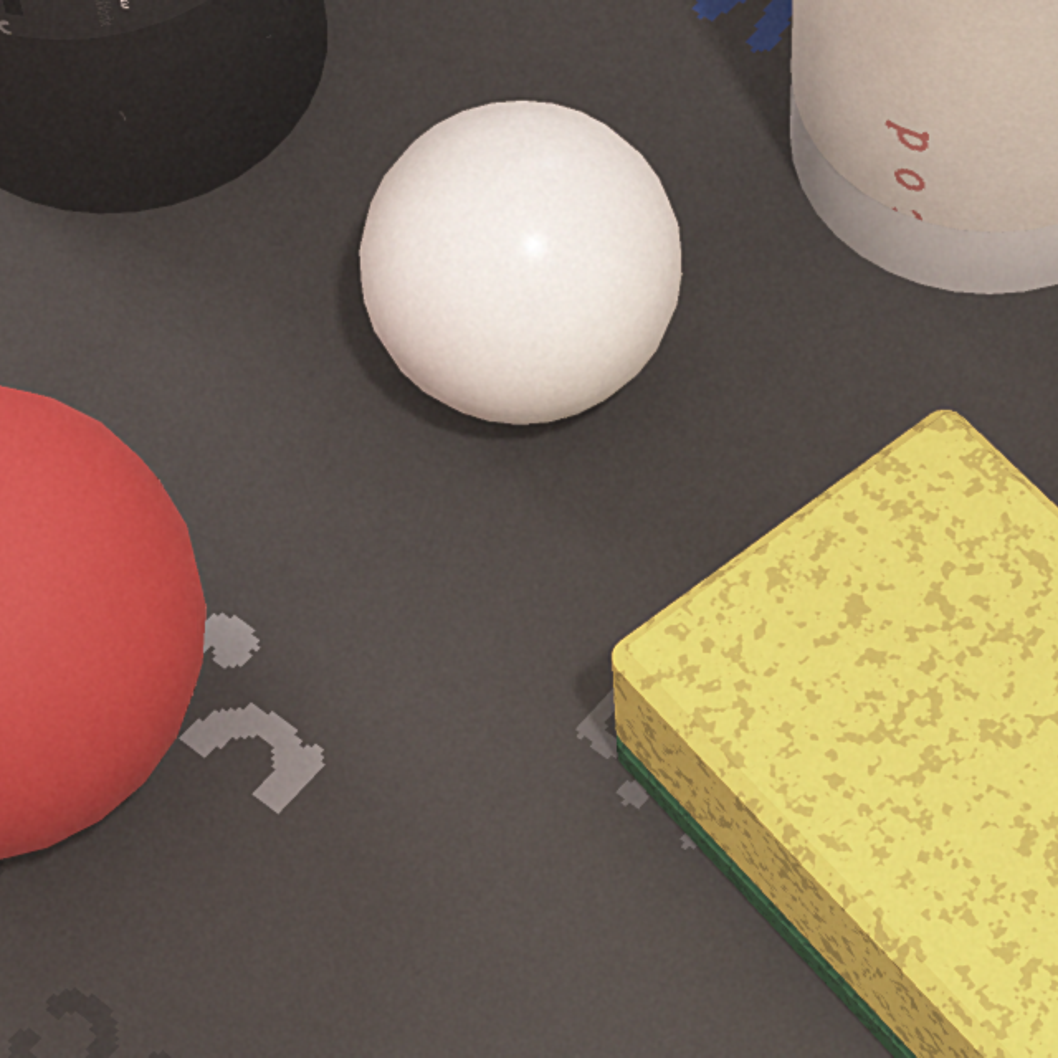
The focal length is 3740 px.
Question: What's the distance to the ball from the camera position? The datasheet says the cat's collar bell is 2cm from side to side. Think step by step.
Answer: Real size ≈ 4.2 cm
Opposite edges: (361, 262), (680, 262)
Apparent size = 680 - 361 = 319 px
Depth = focal length · real size / apparent size = 3740 · 4.2 / 319 = 49.2 cm
